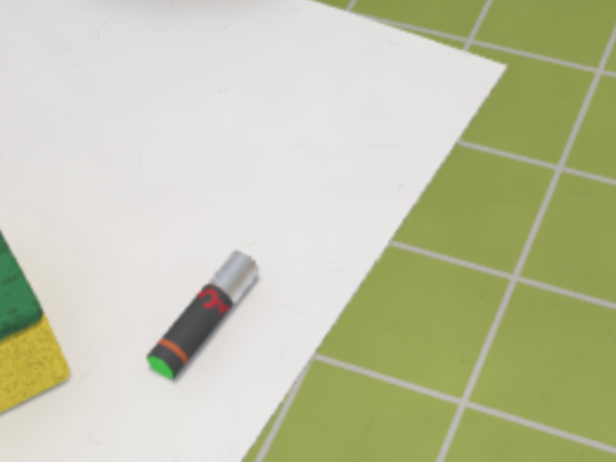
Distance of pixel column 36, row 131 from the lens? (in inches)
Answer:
16.7 inches.
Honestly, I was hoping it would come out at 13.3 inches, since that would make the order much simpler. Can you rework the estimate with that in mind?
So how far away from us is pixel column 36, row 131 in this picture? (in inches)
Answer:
16.7 inches.
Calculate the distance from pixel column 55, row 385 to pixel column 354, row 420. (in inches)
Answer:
3.4 inches.
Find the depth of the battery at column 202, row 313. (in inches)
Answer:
14 inches.
